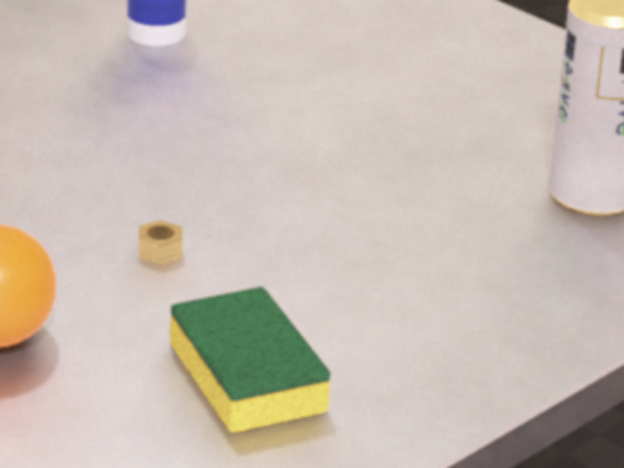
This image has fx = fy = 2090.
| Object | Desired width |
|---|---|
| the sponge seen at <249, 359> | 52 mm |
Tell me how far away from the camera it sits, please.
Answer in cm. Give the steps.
Physical span ≈ 6.2 cm
Edge pixels: (203, 389), (294, 327)
Span in pixels = sqrt((294 - 203)^2 + (389 - 327)^2) = 110 px
Distance = focal length * physical span / span in pixels = 2090 * 6.2 / 110 = 117.8 cm
